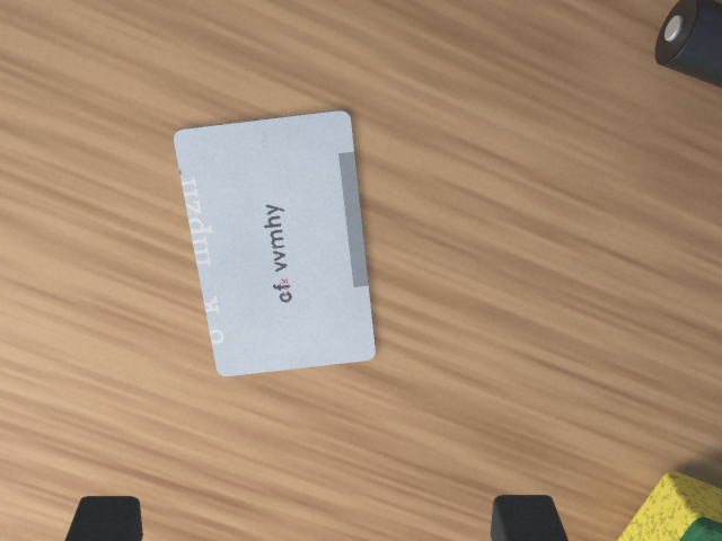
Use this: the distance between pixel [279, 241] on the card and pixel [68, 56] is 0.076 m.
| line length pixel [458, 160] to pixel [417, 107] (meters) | 0.019 |
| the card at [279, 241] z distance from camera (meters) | 0.256 |
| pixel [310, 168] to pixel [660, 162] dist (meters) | 0.099 |
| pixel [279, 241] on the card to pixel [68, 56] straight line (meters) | 0.076 |
